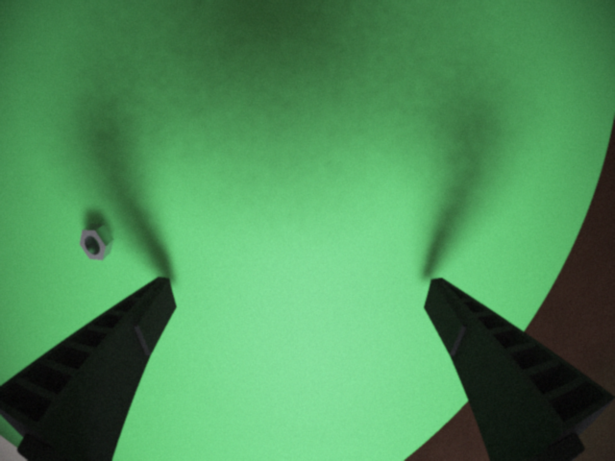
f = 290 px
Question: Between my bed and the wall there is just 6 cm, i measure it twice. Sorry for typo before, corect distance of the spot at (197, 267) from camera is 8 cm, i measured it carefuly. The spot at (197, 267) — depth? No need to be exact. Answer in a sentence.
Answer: The depth of the spot at (197, 267) is 8 cm.

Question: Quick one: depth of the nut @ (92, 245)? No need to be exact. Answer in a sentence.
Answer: The distance from the camera to the nut @ (92, 245) is 7 cm.

